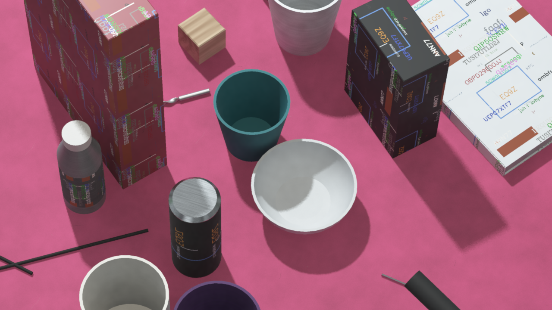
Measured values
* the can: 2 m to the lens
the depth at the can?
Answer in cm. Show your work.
Distance from the camera ≈ 200.0 cm (your figure)
No estimate is needed, so the answer is 200.0 cm.
